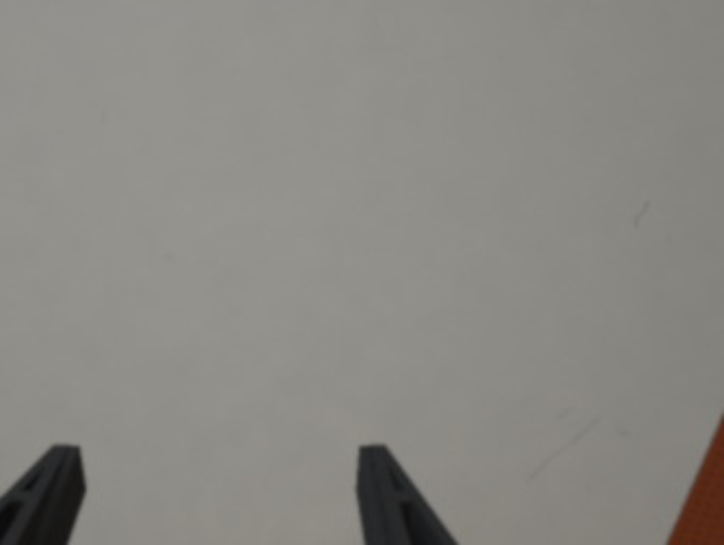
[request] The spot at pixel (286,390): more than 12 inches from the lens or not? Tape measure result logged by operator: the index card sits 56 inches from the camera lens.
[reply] No.
